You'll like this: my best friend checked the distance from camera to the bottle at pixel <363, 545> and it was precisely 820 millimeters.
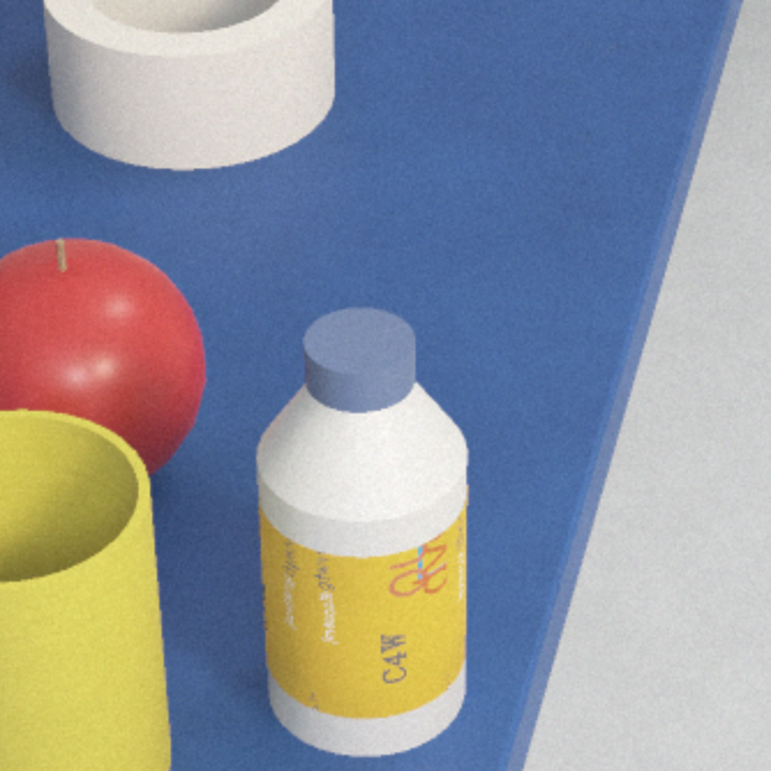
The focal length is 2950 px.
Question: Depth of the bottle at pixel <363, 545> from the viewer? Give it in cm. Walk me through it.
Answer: Depth ≈ 82.0 cm, as given
Answer: 82.0 cm
